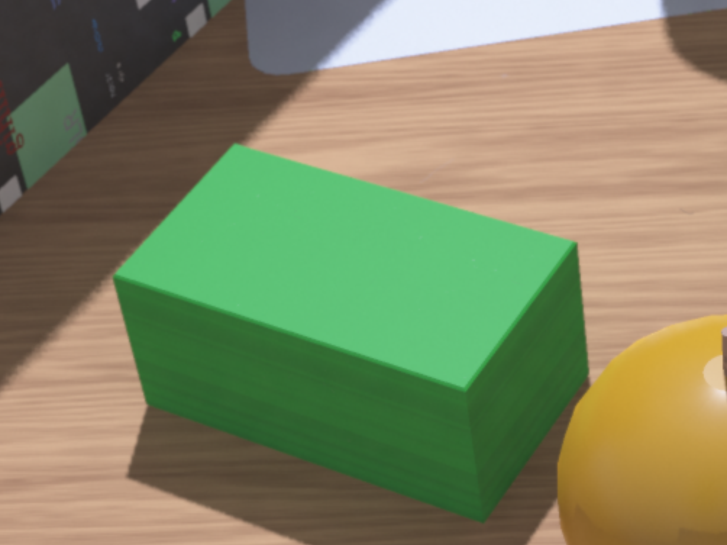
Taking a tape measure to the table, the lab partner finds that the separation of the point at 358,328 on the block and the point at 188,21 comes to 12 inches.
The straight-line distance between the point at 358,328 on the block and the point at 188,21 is 12 inches.
